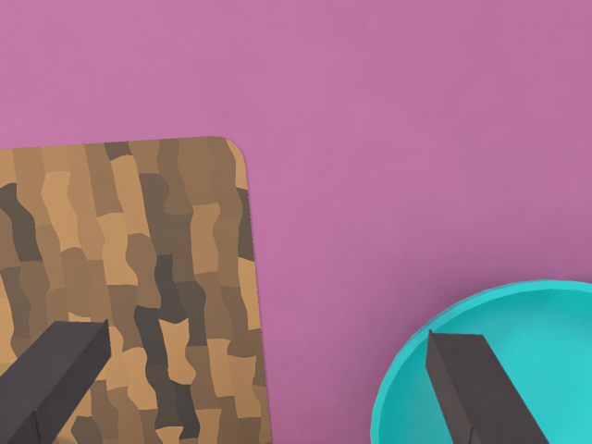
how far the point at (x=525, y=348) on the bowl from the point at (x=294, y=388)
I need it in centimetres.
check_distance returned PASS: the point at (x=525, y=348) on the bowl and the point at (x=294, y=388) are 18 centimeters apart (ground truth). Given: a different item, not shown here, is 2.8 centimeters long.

18 centimeters

